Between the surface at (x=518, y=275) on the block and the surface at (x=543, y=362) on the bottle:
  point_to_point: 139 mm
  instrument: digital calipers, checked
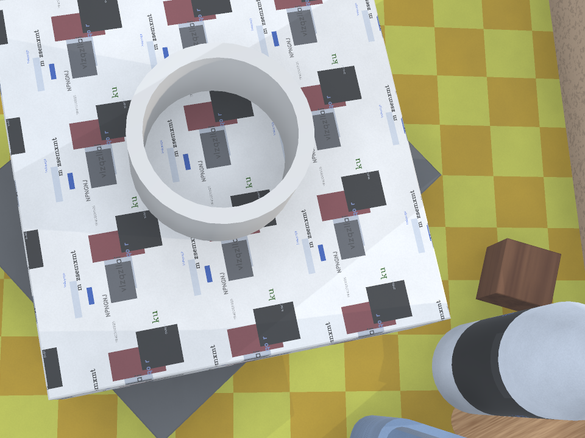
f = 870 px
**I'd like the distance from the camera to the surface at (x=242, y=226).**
About 425 mm.

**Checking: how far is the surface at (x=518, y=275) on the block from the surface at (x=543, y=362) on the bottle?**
139 mm.

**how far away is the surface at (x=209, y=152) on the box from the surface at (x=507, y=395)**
About 205 mm.

